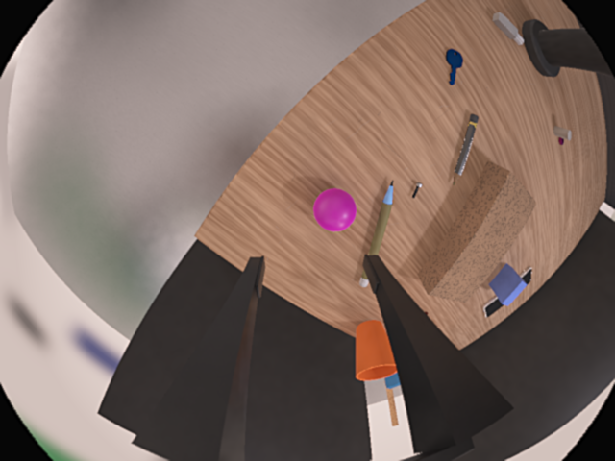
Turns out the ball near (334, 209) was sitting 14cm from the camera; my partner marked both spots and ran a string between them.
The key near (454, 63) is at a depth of 10cm.
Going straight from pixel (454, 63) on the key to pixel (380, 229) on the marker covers 16cm.
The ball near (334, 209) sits 14cm from the camera.
